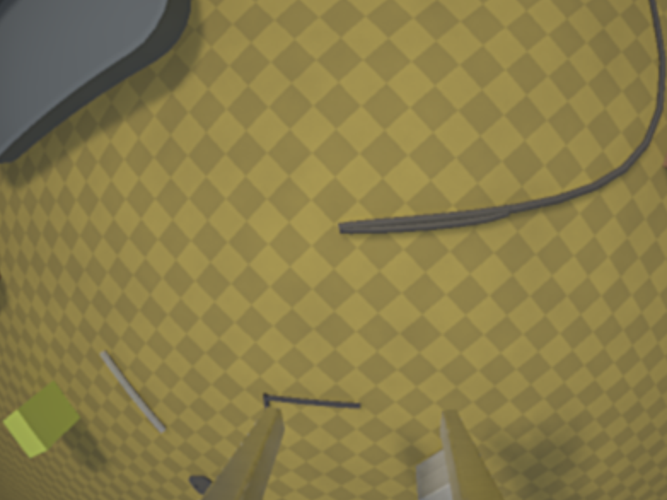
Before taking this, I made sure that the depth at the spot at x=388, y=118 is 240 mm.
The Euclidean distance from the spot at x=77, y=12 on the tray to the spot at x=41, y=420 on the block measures 426 mm.
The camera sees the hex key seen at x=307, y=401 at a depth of 299 mm.
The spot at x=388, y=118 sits 240 mm from the camera.
